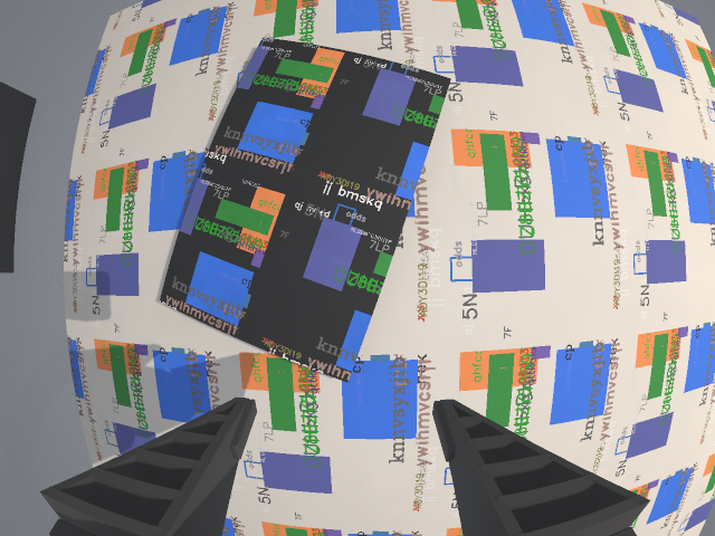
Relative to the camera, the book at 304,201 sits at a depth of 21.7 centimeters.
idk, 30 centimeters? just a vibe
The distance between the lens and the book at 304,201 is 21.7 centimeters.
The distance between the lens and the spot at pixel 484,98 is 22.2 centimeters.
